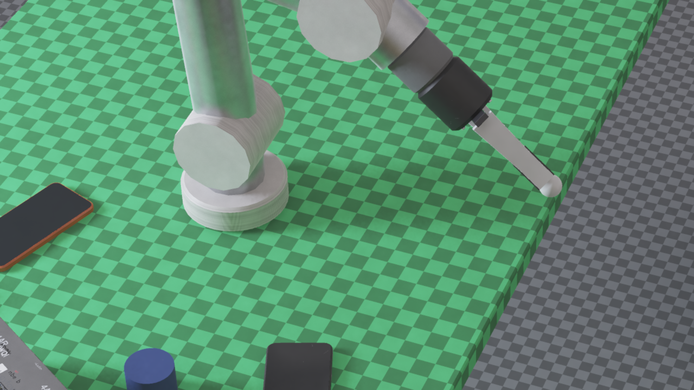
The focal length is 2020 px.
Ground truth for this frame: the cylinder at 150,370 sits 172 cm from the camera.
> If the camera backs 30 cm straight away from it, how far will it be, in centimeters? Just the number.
202
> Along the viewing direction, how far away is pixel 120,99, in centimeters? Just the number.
207
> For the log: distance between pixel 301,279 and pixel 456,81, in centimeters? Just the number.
25
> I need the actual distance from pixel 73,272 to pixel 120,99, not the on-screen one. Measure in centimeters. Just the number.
26
